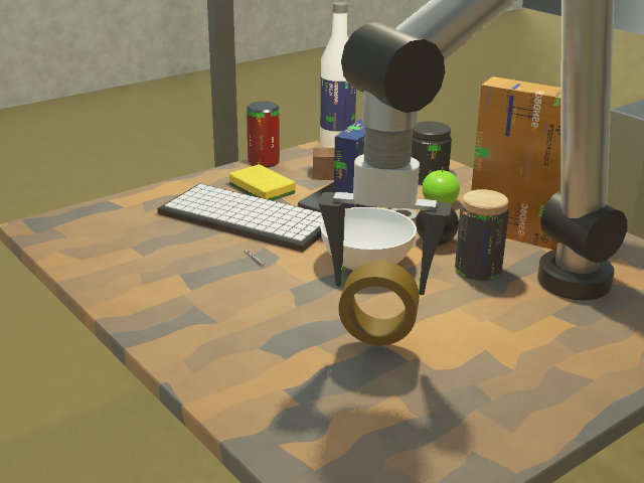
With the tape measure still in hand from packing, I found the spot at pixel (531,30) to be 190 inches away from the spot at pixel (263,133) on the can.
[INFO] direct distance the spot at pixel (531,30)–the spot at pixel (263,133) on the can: 190 inches.
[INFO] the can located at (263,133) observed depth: 69 inches.
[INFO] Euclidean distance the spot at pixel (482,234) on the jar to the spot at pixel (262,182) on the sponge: 19 inches.
